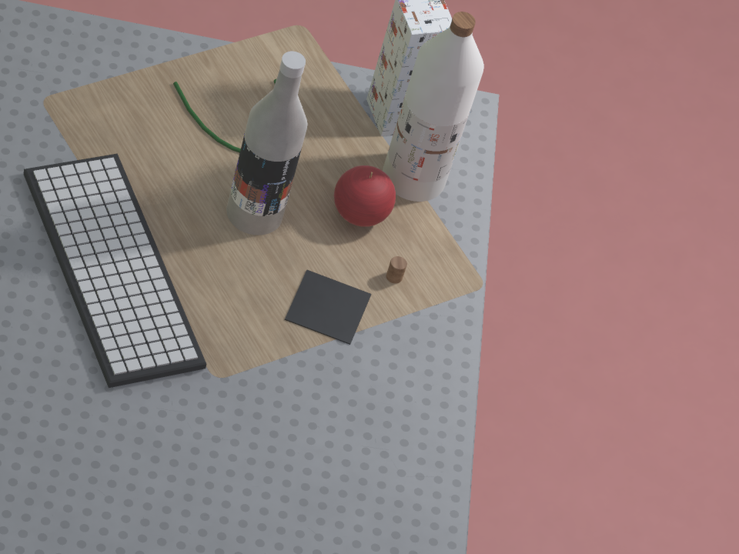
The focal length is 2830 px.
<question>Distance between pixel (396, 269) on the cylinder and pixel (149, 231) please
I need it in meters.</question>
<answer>0.33 m</answer>
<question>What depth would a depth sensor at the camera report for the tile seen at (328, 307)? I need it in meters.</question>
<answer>3.69 m</answer>
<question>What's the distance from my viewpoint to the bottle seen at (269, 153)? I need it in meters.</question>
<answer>3.62 m</answer>
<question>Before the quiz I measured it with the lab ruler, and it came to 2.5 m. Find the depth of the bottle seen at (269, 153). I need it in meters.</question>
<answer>2.5 m</answer>
